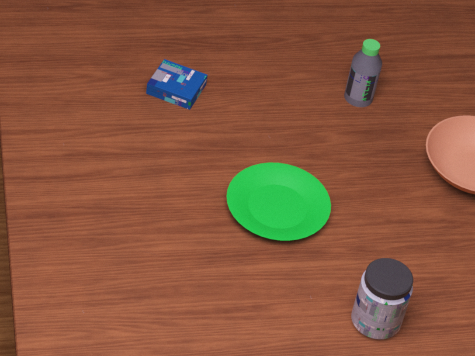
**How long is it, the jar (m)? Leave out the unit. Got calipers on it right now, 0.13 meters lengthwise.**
0.13

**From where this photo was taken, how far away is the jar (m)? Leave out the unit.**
2.09

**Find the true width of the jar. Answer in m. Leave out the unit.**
0.08

